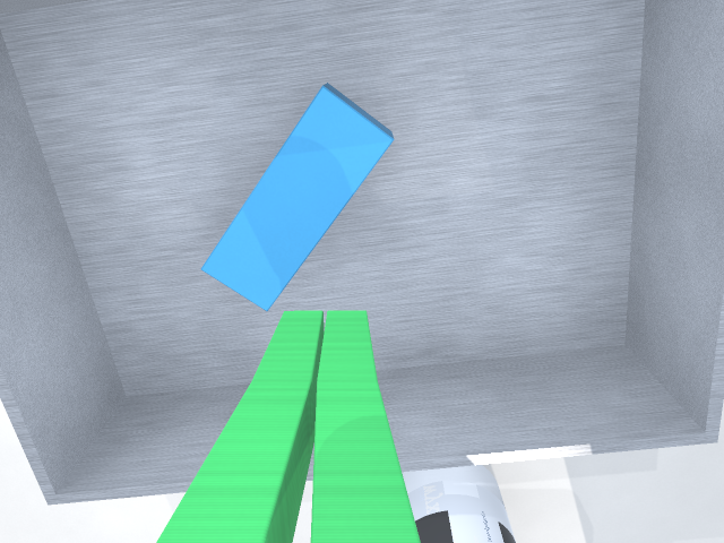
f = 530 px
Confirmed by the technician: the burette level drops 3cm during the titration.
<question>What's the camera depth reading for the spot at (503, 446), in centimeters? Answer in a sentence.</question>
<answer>The scene depth at the spot at (503, 446) is 16cm.</answer>
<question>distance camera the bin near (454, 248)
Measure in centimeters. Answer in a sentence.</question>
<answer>The bin near (454, 248) is at a depth of 18.9cm.</answer>
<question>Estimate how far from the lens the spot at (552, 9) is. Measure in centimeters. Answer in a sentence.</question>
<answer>Relative to the camera, the spot at (552, 9) sits at a depth of 16.1cm.</answer>
